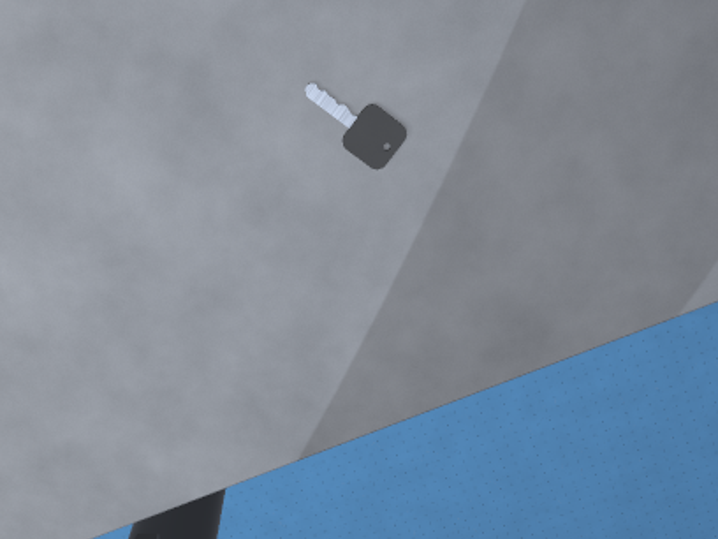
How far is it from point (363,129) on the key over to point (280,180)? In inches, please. Just about 2.1 inches.
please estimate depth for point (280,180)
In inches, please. I'd estimate 15.8 inches.
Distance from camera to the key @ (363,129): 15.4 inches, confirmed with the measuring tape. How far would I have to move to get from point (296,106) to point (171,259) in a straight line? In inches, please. 4.4 inches
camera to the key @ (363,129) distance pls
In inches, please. That's 15.4 inches.
